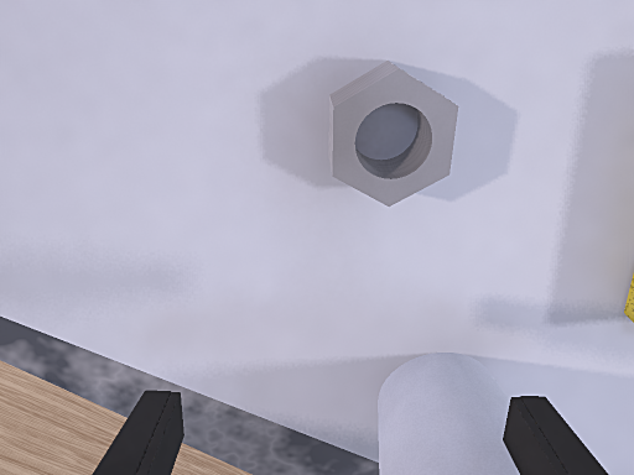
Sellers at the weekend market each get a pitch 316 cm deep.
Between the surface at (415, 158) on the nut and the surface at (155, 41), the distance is 9.3 cm.
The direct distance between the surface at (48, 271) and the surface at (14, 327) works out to 3.4 cm.
